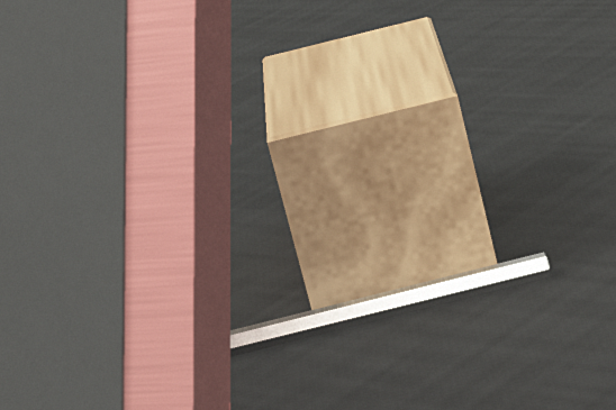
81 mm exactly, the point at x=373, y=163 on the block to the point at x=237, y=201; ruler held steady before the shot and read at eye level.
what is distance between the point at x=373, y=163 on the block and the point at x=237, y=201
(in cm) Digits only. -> 8.1
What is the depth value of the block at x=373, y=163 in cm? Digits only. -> 36.4
